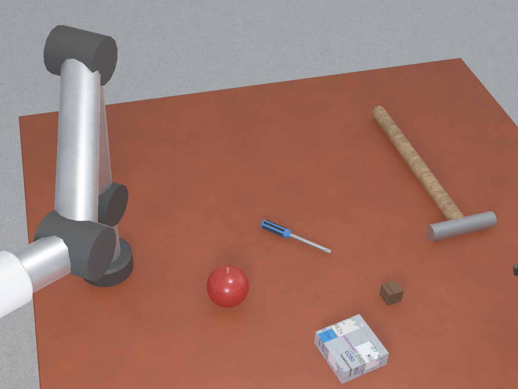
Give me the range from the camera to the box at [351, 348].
1046 mm

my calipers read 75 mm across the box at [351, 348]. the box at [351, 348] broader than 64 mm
yes

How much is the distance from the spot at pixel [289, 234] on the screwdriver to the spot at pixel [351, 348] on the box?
239 mm

